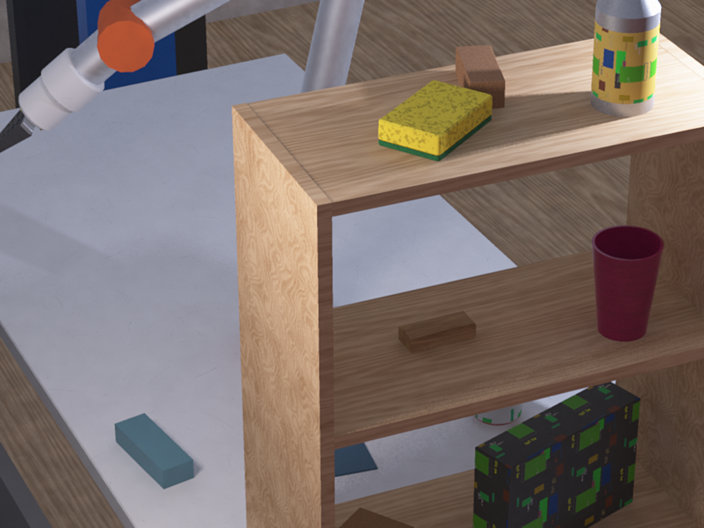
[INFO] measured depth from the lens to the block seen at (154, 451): 275 centimeters
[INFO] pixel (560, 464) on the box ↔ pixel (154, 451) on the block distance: 53 centimeters
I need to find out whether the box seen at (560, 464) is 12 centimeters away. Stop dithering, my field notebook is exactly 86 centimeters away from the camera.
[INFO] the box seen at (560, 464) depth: 254 centimeters
